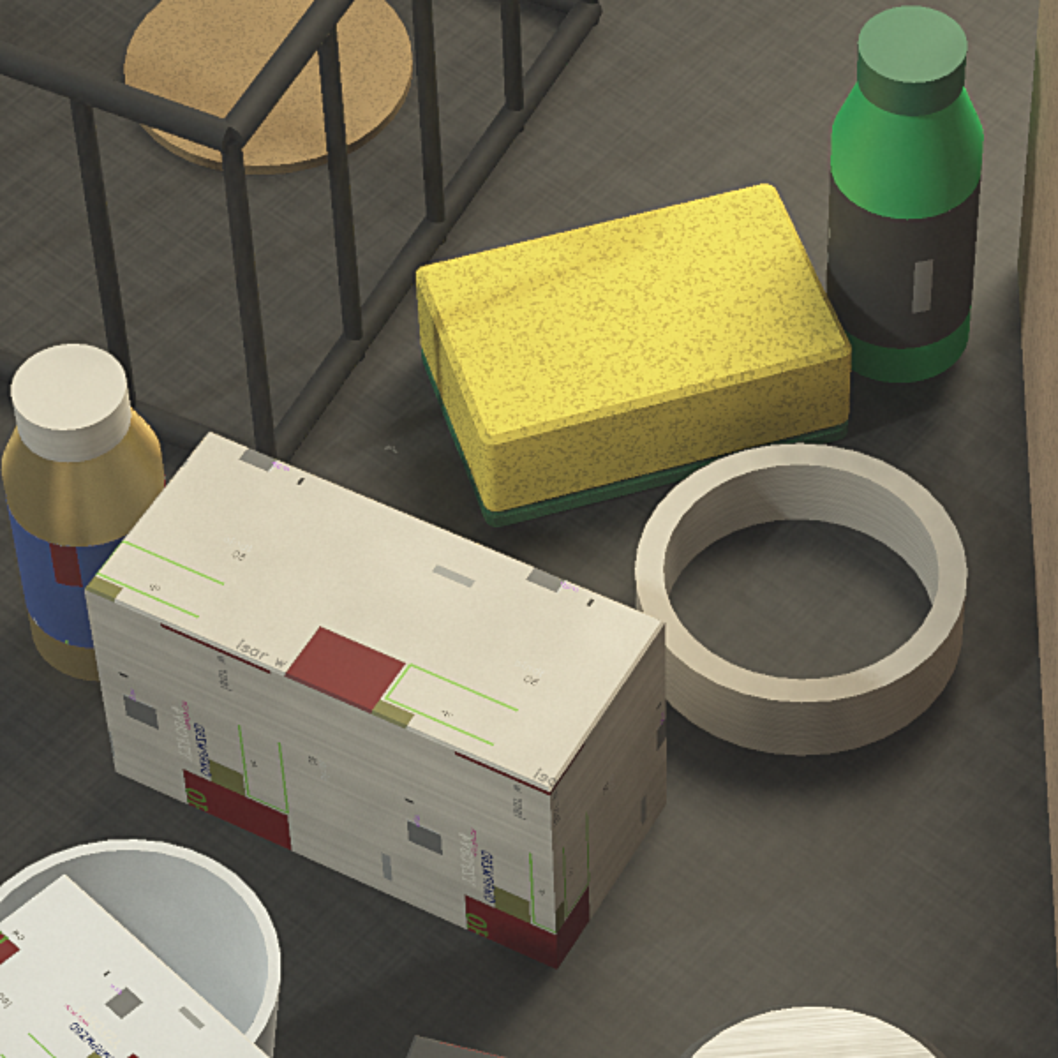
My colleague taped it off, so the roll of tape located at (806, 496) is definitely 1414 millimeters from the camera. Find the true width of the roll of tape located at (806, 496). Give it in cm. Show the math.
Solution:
Depth = 141.4 cm (given)
Opposite edges: (635, 599), (963, 599)
Size in pixels = 963 - 635 = 328 px
Focal length ≈ 4370 px
Physical size = depth · size in pixels / focal length = 141.4 · 328 / 4370 = 10.6 cm
